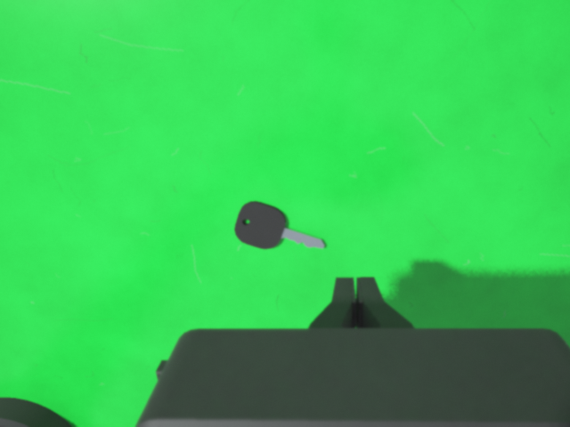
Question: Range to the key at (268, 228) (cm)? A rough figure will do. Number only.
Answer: 24

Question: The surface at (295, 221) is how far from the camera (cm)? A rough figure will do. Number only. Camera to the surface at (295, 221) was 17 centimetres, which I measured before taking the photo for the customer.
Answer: 17

